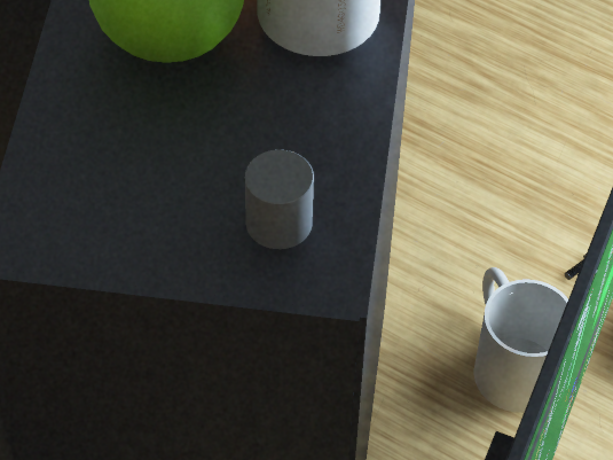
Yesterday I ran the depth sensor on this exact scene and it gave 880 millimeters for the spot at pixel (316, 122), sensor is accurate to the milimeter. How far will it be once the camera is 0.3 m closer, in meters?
0.58

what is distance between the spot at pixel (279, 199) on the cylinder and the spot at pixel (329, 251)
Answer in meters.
0.045

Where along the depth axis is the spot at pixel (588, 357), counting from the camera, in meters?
1.23

